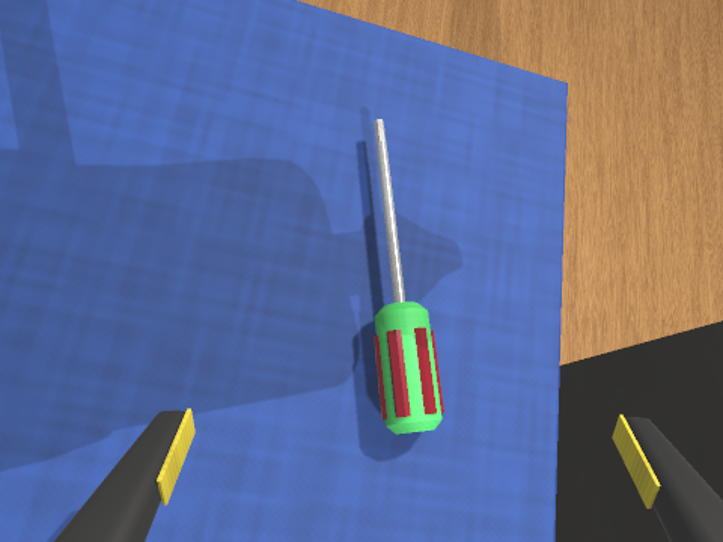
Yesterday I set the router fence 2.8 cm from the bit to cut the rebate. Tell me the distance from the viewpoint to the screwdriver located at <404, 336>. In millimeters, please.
Maybe 186 millimetres.
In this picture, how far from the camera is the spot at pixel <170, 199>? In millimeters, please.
204 millimetres.
